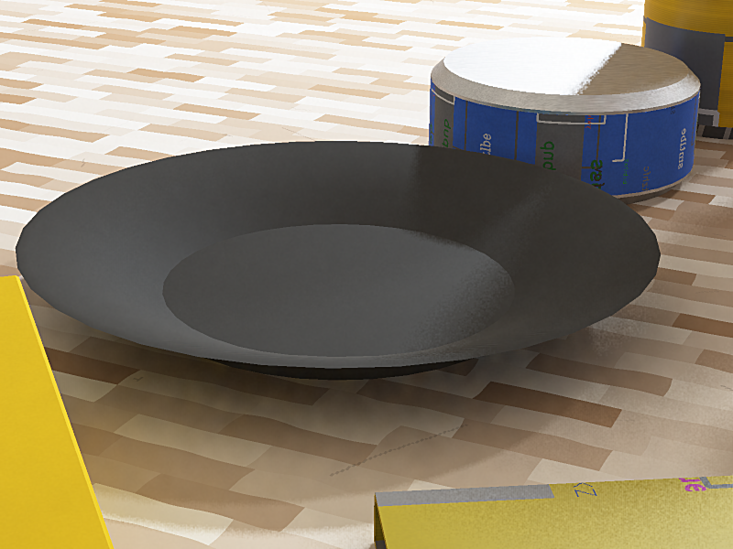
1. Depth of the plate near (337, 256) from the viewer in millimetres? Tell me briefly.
The plate near (337, 256) sits about 390 mm away.
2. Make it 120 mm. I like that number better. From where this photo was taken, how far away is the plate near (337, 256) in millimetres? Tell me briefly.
Maybe 390 mm.
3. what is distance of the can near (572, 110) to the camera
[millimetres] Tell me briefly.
Somewhere near 425 mm.
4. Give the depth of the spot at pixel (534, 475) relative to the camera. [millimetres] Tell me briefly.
It's roughly 290 mm from the lens.
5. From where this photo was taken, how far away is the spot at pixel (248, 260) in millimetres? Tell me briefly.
387 mm or so.
